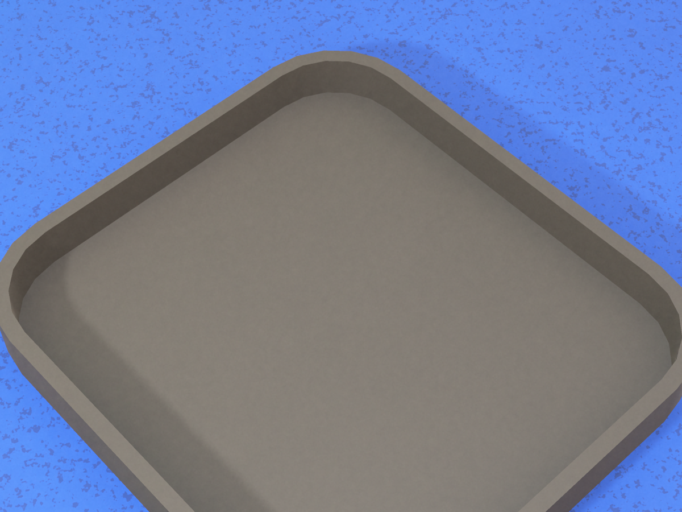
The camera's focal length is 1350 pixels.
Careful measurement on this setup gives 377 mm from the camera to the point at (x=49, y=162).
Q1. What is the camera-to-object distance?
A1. 377 mm

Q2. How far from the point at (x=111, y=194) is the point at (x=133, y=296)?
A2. about 28 mm

